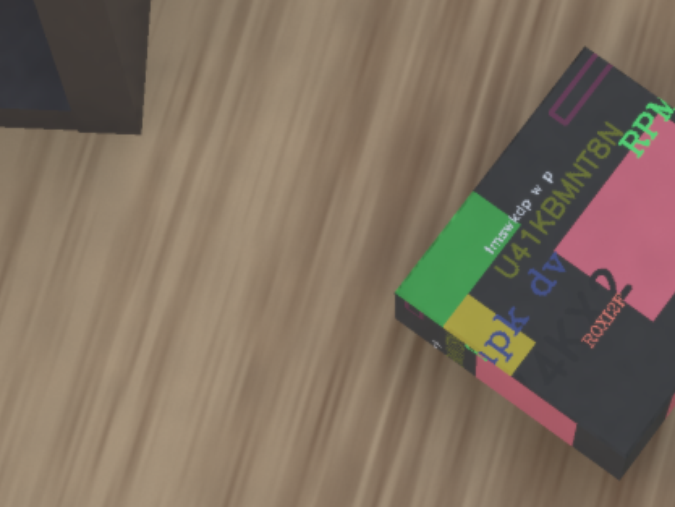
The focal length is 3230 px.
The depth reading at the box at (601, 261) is 0.805 m.
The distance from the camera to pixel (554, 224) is 0.808 m.
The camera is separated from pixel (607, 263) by 0.805 m.
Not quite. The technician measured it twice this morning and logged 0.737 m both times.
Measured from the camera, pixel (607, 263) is 0.737 m away.
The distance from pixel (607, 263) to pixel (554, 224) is 0.015 m.
